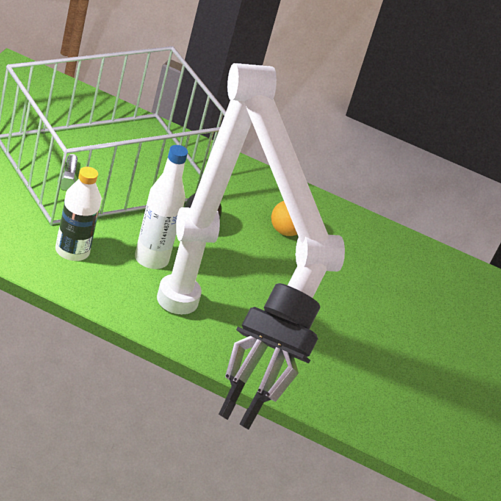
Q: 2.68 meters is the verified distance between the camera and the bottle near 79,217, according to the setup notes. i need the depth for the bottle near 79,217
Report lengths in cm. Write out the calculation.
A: Distance from the camera = 268.0 cm (as stated)
No estimate is needed, so the answer is 268.0 cm.
